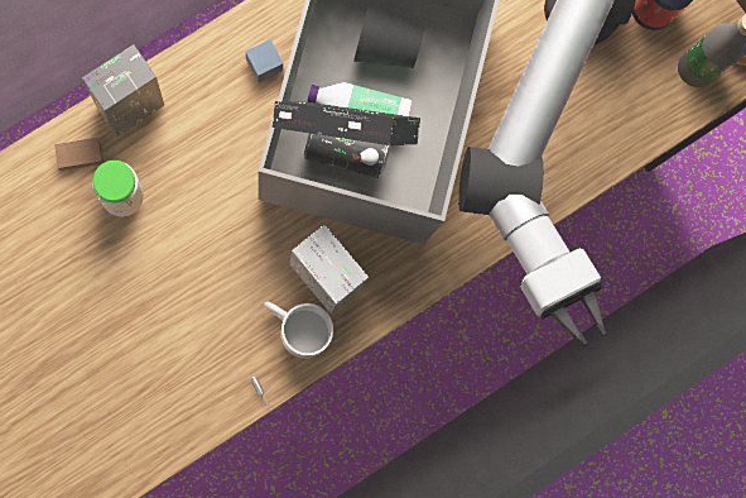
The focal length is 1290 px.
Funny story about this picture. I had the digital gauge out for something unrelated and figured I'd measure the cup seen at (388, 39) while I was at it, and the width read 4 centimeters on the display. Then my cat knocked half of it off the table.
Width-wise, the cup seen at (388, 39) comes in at 4 centimeters.
